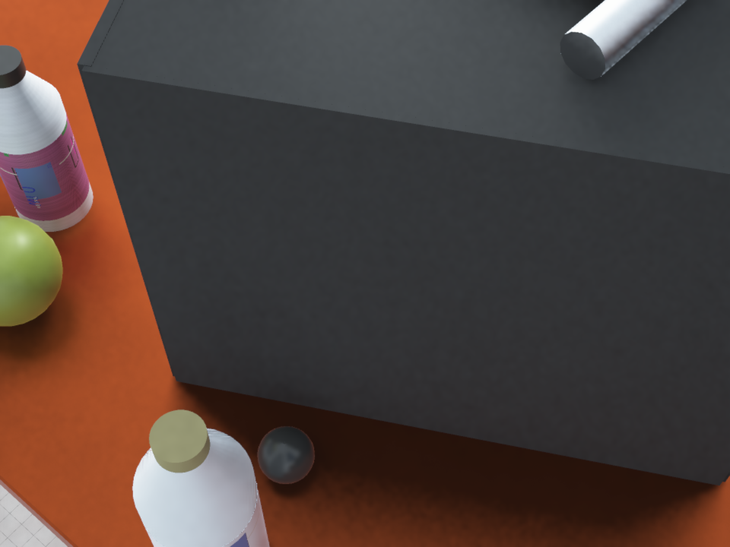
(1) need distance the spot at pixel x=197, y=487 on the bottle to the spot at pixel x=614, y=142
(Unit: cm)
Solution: About 27.9 centimetres
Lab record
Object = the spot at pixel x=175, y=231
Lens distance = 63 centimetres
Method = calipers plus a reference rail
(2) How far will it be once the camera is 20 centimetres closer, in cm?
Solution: 43 centimetres
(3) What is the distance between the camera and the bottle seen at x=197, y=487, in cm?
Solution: About 56.8 centimetres
